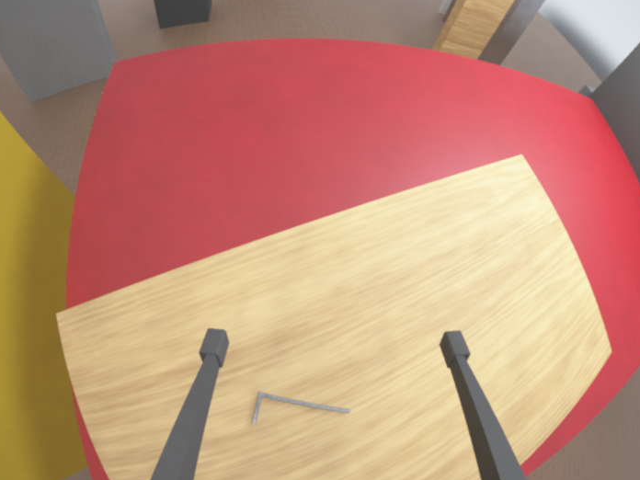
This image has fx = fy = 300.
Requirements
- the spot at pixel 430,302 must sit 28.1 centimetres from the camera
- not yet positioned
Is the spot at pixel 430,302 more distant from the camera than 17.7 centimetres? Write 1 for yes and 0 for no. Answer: 1
